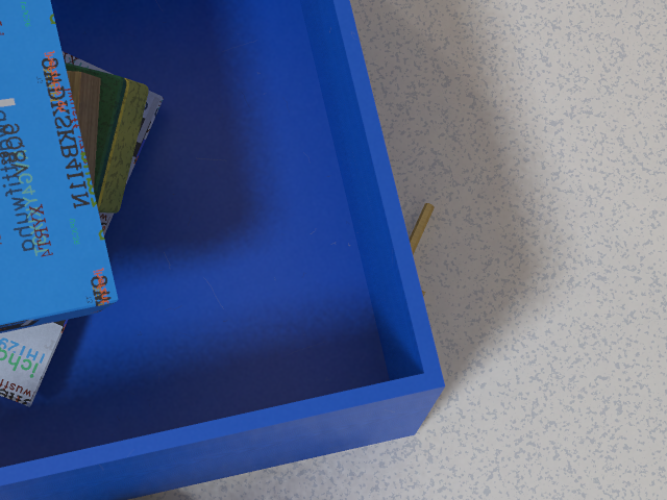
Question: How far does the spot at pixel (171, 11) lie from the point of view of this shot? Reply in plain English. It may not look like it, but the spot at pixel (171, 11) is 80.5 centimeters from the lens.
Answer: From what you told me, 80.5 centimeters.

